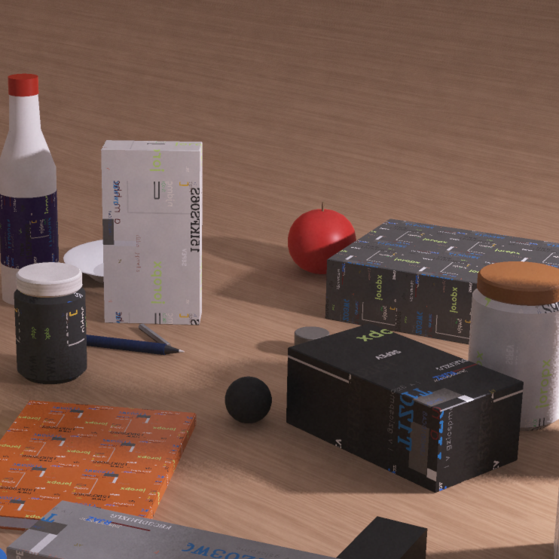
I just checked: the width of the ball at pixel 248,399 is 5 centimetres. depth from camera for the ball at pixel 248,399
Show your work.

True size = 5.0 cm (given)
Opposite edges: (224, 400), (271, 400)
Size in pixels = 271 - 224 = 47 px
Focal length ≈ 1560 px
Distance from the camera = focal length * true size / size in pixels = 1560 * 5.0 / 47 = 166.0 cm
